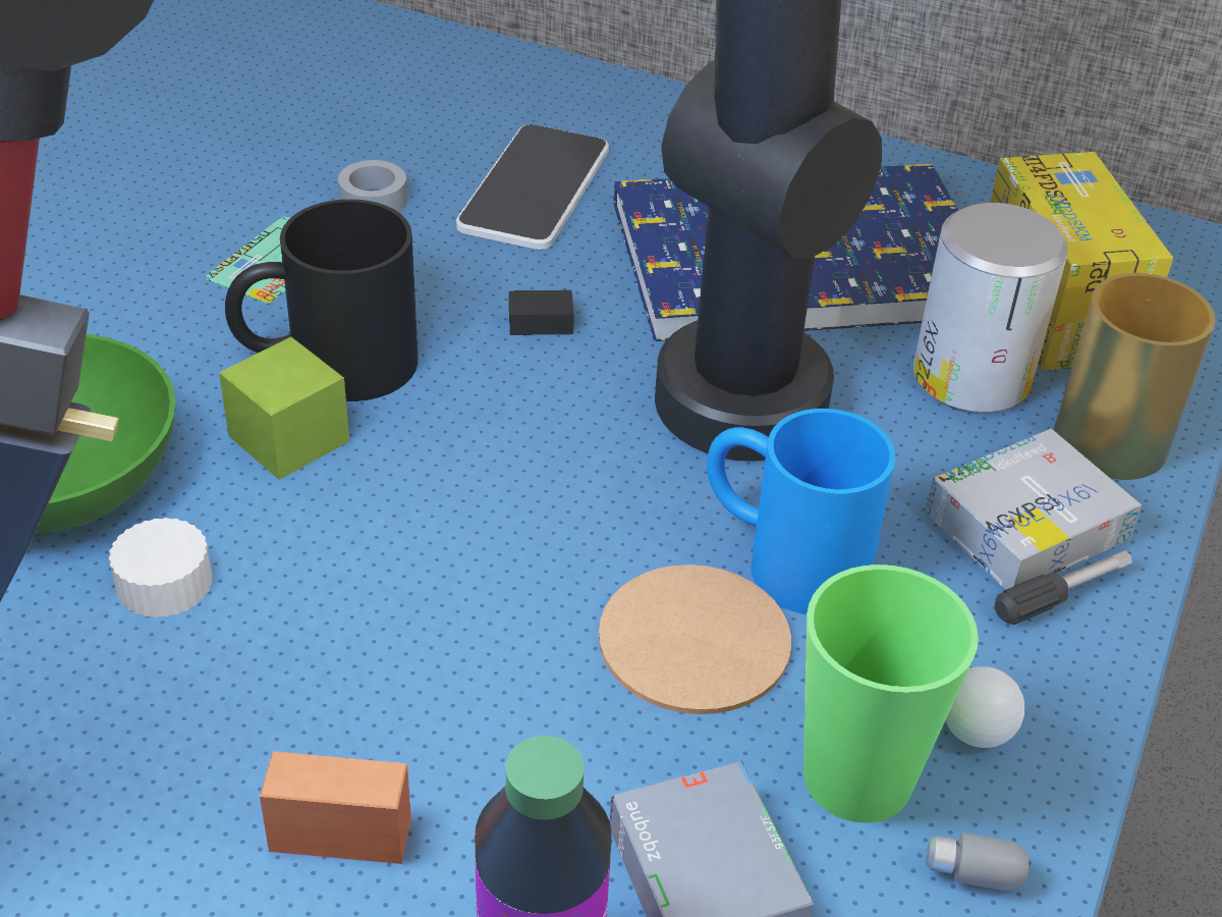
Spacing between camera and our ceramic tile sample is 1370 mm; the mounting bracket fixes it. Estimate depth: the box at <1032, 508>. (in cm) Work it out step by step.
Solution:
Actual size: about 9.5 cm
Opposite edges: (956, 541), (1108, 477)
Size in the image = sqrt((1108 - 956)^2 + (541 - 477)^2) = 165 px
Focal length: about 1660 px
Distance from the camera = focal length * actual size / size in the image = 1660 * 9.5 / 165 = 95.6 cm
